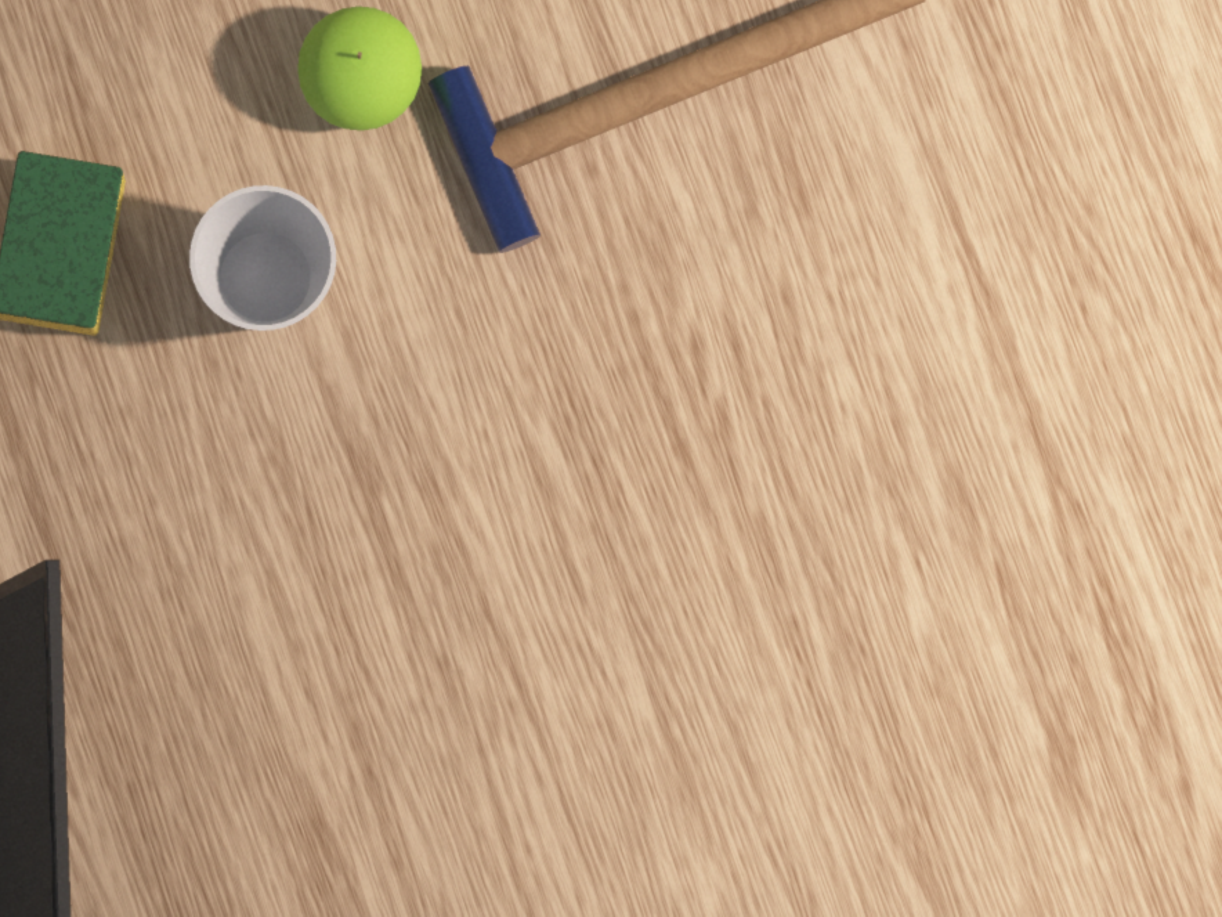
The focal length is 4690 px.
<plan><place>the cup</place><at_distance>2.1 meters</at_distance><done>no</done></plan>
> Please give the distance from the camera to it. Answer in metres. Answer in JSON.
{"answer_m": 2.78}
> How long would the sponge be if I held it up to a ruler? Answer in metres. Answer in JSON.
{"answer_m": 0.1}
